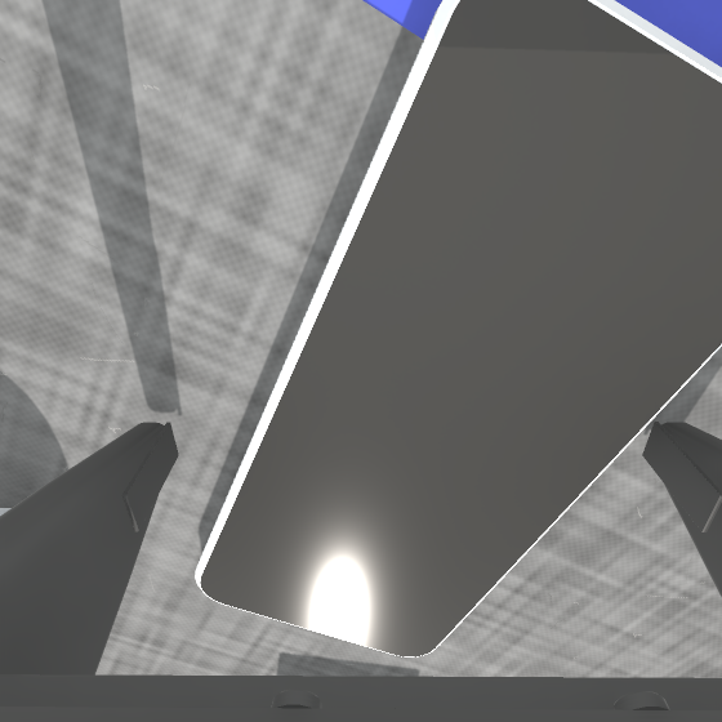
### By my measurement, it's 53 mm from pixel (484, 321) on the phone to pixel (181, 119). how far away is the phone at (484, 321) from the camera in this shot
about 73 mm

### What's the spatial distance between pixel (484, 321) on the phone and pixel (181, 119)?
53 mm

